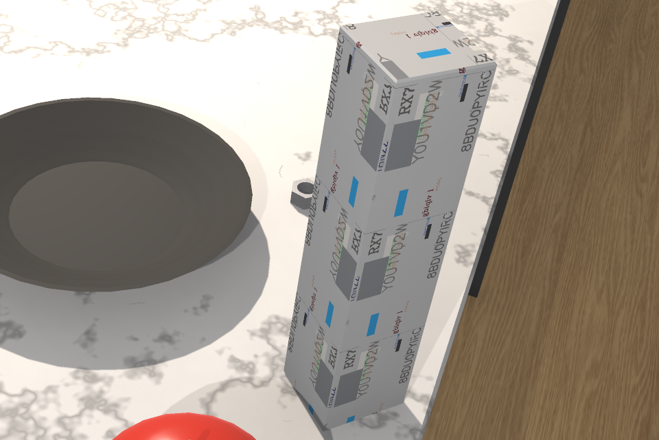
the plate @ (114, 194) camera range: 22.4 in
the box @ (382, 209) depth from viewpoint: 15.4 in
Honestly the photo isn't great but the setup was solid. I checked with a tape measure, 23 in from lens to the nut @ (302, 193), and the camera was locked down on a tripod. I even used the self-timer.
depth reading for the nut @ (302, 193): 23 in
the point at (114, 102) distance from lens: 23.7 in
